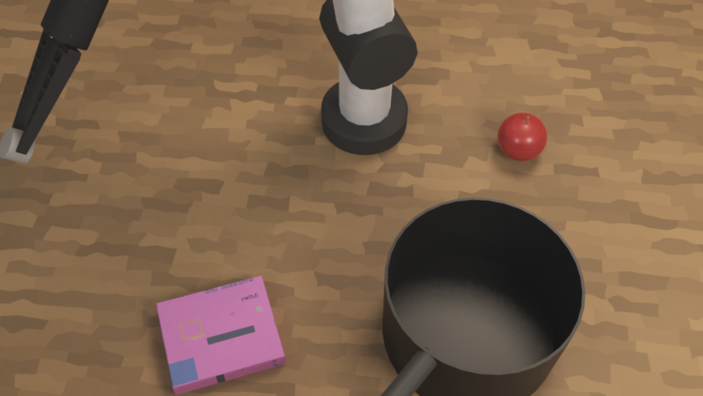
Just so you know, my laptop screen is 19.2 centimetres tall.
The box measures 11.9 centimetres across.
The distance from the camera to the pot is 92 centimetres.
